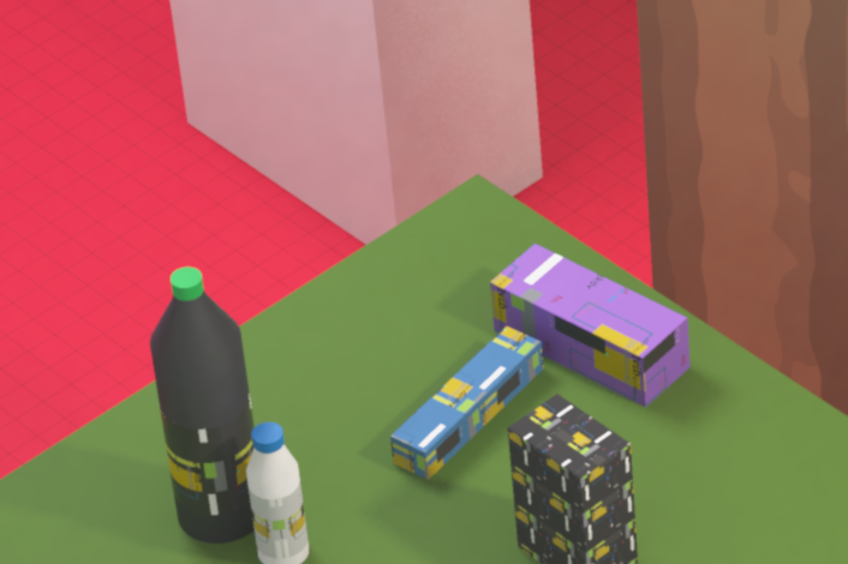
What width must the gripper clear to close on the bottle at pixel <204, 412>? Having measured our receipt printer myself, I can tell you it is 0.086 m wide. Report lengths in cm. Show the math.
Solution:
Distance from the camera ≈ 424.4 cm
Opposite edges: (161, 411), (249, 398)
Size in pixels = √((249 - 161)² + (411 - 398)²) = 89 px
Focal length ≈ 4420 px
Real size = distance from the camera · size in pixels / focal length = 424.4 · 89 / 4420 = 8.5 cm
